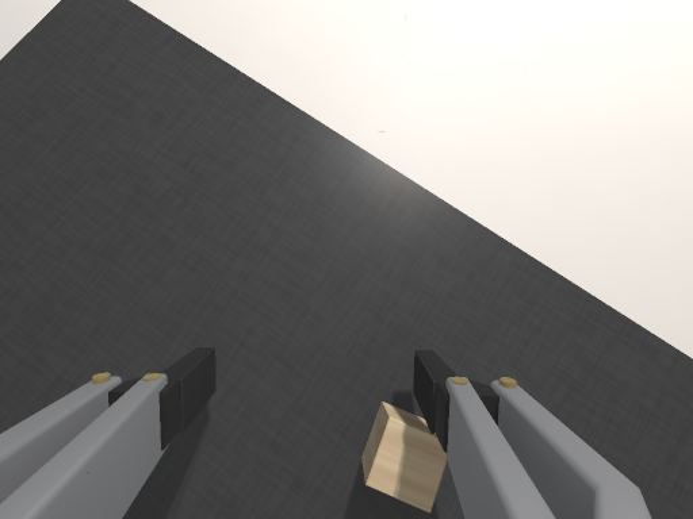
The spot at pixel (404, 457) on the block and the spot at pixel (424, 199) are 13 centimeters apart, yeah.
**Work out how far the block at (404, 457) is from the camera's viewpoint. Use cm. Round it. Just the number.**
14

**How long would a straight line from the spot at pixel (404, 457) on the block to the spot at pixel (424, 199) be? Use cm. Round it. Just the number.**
13

